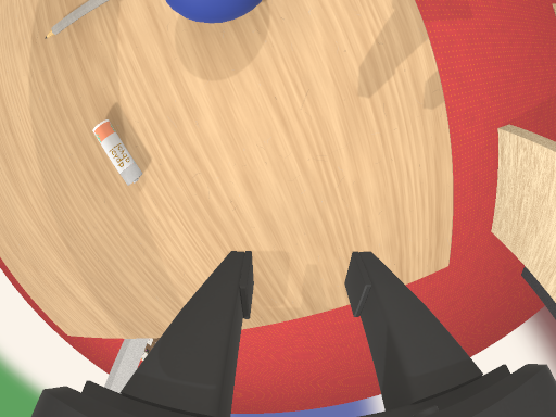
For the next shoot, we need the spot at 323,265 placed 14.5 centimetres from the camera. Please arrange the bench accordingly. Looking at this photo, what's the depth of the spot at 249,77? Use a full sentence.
Along the camera's viewing axis, the spot at 249,77 is 12.5 centimetres out.
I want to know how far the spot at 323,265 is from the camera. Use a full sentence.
The camera depth at the spot at 323,265 is 19.2 centimetres.
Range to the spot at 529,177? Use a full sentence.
The spot at 529,177 has a depth from the camera of 73.3 centimetres.
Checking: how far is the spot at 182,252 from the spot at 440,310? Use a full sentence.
Measured point to point, the spot at 182,252 and the spot at 440,310 are 226.5 centimetres apart.
